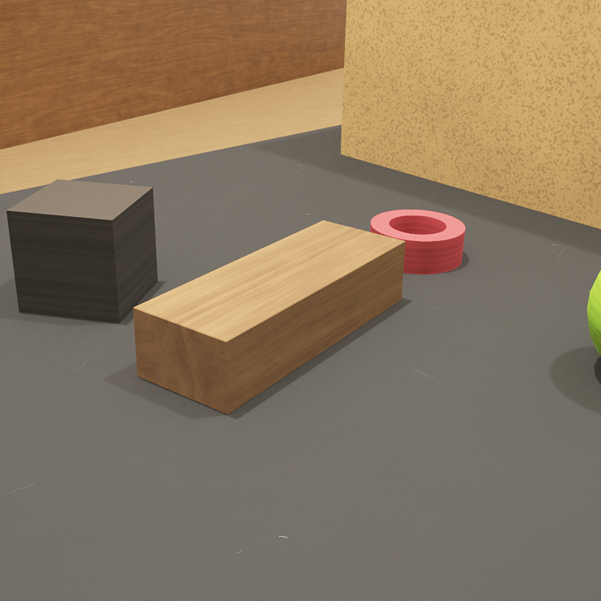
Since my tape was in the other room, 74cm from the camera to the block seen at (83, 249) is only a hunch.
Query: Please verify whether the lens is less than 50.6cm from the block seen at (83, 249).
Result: yes
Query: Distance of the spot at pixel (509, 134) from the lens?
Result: about 57.1cm
